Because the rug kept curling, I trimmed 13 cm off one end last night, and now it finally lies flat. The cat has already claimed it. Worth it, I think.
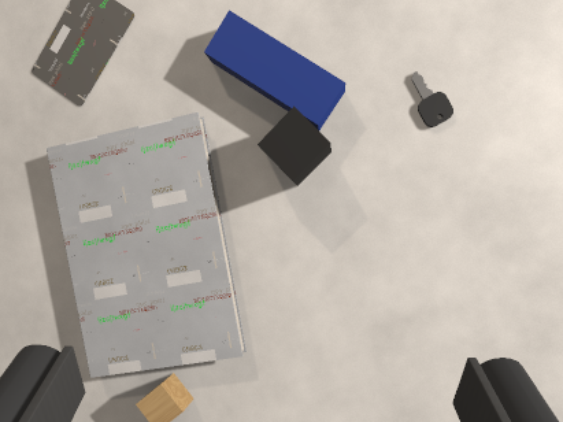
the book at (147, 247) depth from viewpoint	34 cm
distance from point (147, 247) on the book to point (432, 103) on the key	24 cm
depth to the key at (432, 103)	33 cm
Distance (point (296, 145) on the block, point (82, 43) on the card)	20 cm
